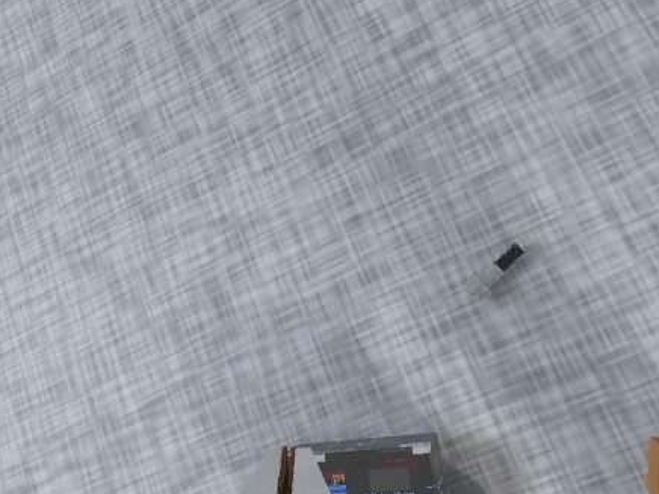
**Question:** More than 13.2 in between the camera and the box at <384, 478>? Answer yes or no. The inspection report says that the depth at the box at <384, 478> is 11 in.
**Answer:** no

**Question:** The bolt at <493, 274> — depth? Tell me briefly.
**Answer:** Depth: 12 in.

